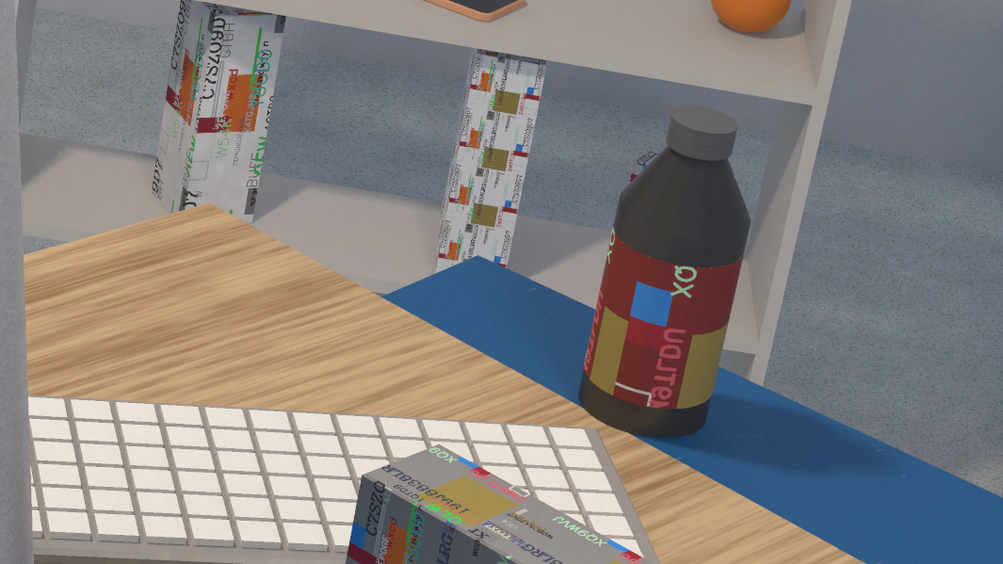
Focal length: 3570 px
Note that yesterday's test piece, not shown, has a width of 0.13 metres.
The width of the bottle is 0.06 metres.
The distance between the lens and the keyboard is 1.47 metres.
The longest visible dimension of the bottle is 0.15 metres.
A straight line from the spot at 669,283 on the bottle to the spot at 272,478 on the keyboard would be 0.21 metres long.
